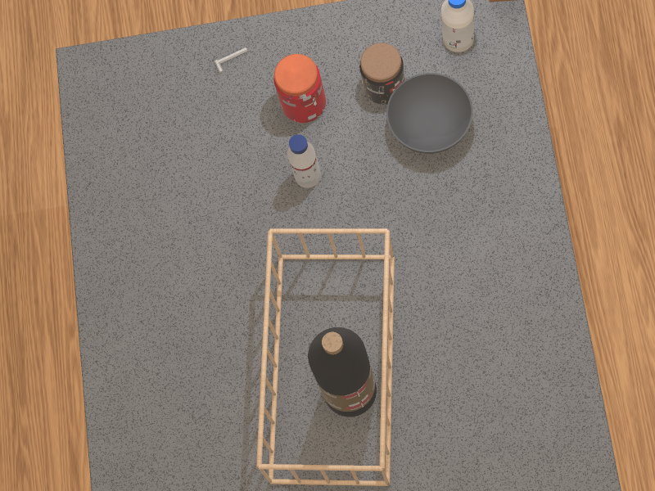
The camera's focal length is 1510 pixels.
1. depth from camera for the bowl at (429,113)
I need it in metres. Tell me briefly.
It's 2.63m away.
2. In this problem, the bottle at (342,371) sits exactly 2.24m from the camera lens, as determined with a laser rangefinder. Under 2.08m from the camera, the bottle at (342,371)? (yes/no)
no
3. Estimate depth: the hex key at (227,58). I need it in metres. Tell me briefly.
It's 2.7m away.
